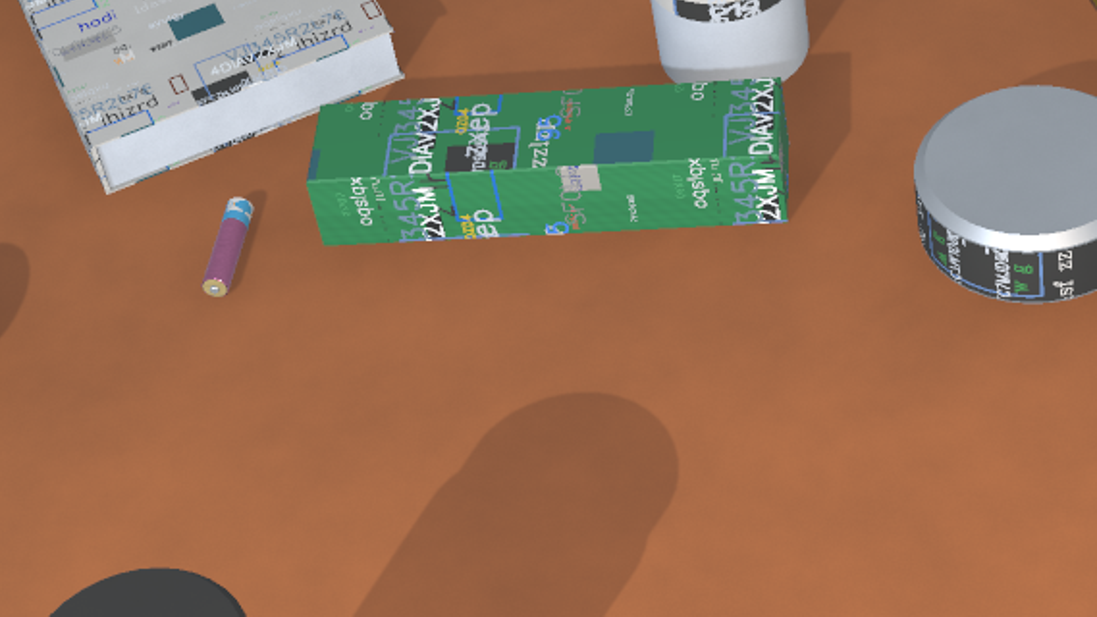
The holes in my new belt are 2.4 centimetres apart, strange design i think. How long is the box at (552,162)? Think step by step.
Depth ≈ 110.0 cm
Edge pixels: (308, 174), (788, 149)
Span in the image = √((788 - 308)² + (174 - 149)²) = 481 px
Focal length ≈ 2940 px
Actual span = depth × span in the image / focal length = 110.0 × 481 / 2940 = 18.0 cm
